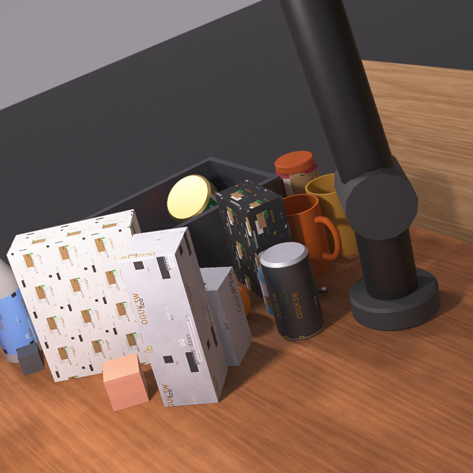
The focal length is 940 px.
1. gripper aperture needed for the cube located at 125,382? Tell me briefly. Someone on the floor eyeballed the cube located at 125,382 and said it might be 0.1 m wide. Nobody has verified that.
Approximately 0.05 m.
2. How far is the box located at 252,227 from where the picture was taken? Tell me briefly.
About 1.35 m from the camera.
